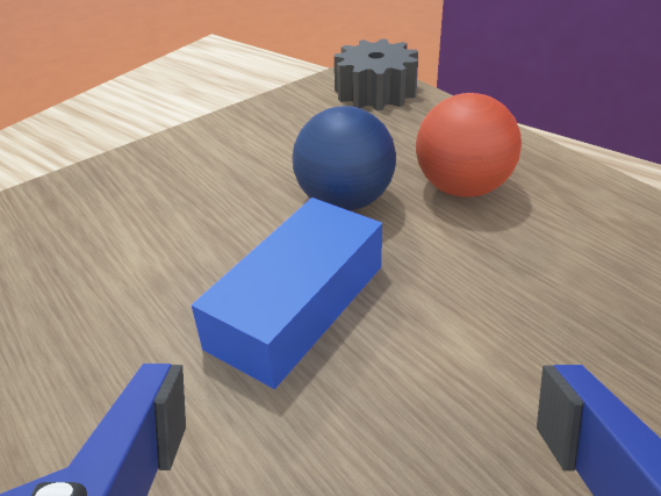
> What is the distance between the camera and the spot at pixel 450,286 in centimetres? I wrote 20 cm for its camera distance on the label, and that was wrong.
The camera sees the spot at pixel 450,286 at a depth of 23 cm.
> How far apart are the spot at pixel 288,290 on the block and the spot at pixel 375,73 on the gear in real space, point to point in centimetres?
The spot at pixel 288,290 on the block and the spot at pixel 375,73 on the gear are 16 cm apart.
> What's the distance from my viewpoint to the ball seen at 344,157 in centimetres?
Relative to the camera, the ball seen at 344,157 sits at a depth of 24 cm.
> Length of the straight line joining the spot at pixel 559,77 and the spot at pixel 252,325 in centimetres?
The 3D distance between the spot at pixel 559,77 and the spot at pixel 252,325 comes to 57 cm.
